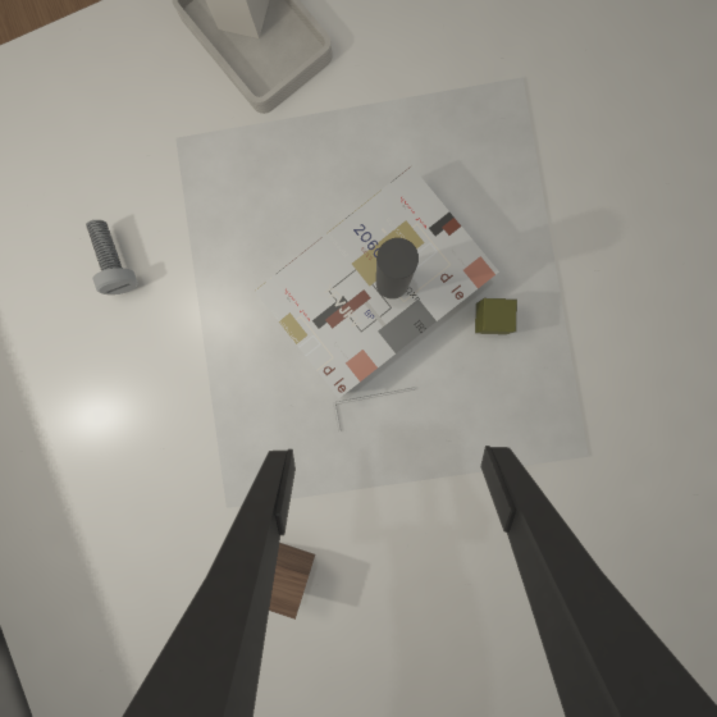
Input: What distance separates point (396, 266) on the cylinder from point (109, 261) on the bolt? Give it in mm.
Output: 301 mm
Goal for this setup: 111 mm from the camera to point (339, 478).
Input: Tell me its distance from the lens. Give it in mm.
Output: 398 mm
